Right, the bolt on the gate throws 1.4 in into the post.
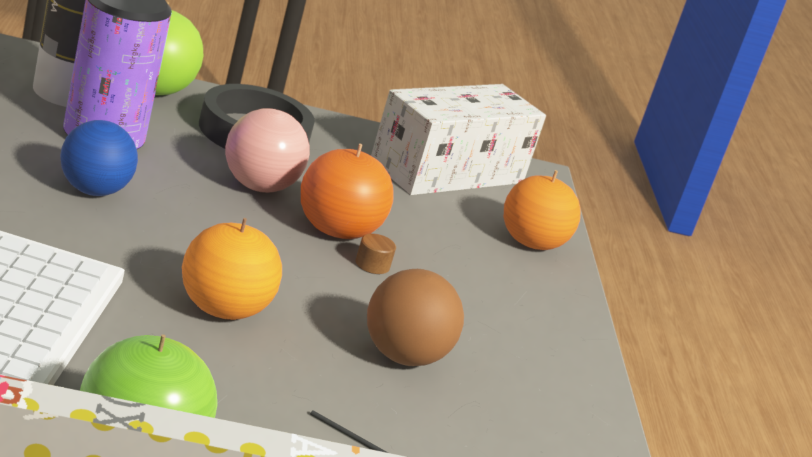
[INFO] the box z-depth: 50.1 in.
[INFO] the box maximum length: 5.8 in.
